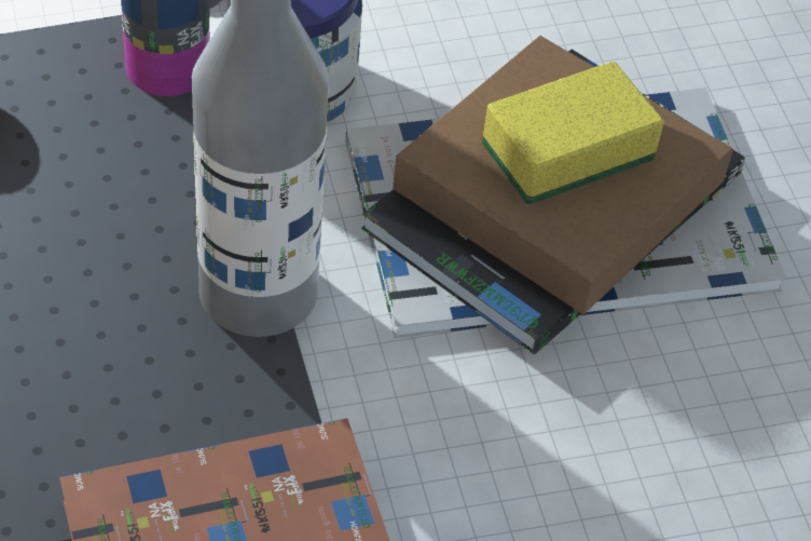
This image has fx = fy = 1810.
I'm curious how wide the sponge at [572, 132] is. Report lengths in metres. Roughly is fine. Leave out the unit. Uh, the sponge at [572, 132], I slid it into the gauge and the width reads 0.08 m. 0.08
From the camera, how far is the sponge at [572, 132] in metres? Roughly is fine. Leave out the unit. 1.31
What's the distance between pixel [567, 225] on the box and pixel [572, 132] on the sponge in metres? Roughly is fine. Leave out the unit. 0.07
